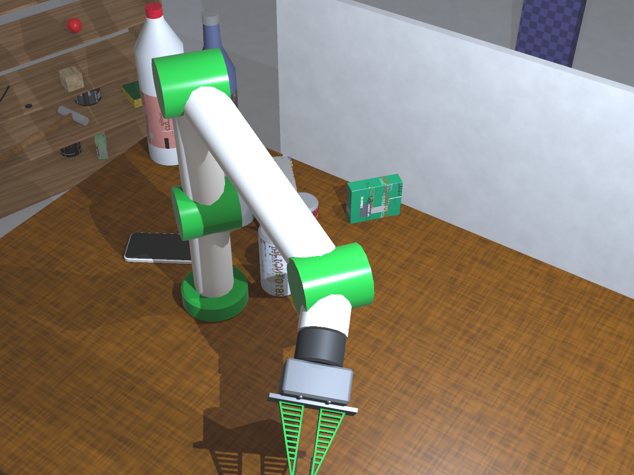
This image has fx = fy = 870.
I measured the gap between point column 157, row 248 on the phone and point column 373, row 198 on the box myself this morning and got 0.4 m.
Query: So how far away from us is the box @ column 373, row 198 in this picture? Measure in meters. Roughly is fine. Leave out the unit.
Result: 1.6
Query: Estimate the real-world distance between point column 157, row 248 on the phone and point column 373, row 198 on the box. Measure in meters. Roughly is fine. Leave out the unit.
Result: 0.4
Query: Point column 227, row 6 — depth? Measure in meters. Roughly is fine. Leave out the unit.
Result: 3.8
